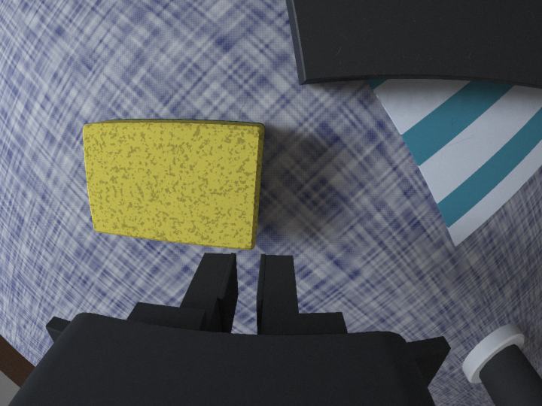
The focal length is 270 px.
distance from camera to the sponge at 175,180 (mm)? Close to 128 mm.
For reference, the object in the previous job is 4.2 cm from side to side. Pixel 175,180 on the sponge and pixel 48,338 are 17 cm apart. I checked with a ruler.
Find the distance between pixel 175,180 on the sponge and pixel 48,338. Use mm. It comes to 170 mm.
